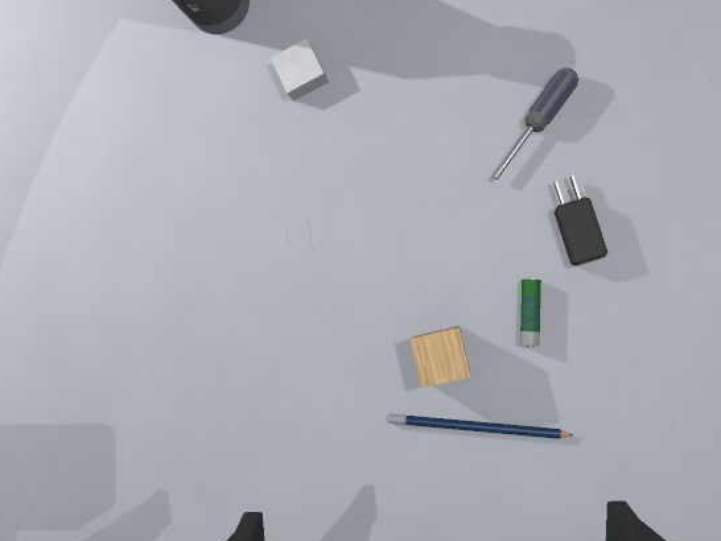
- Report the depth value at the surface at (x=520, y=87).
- 43.4 centimeters.
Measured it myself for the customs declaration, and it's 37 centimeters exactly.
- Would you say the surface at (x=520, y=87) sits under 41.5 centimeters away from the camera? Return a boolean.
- True
